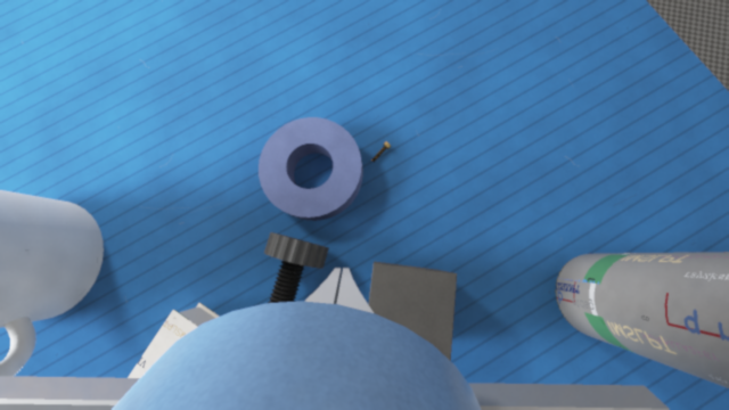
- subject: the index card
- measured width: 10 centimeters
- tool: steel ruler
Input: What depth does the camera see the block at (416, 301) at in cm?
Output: 15.5
